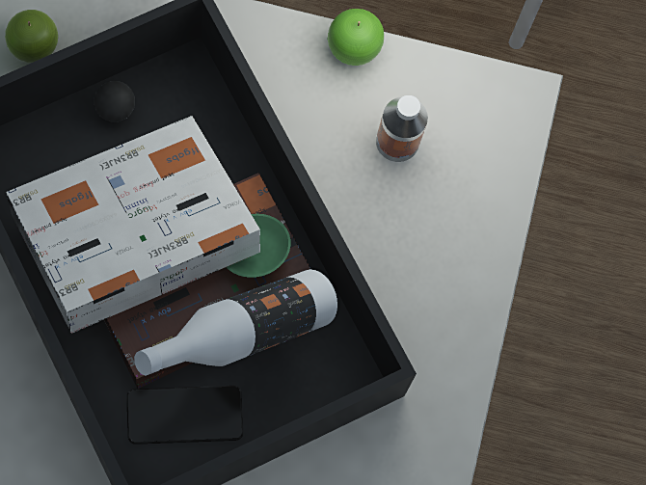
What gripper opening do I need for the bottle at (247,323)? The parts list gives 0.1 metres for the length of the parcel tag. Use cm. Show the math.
Depth ~ 203.7 cm
Edge pixels: (224, 300), (245, 356)
Apparent span = sqrt((245 - 224)**2 + (356 - 300)**2) = 60 px
Focal length ~ 1660 px
True span = depth * apparent span / focal length = 203.7 * 60 / 1660 = 7.4 cm
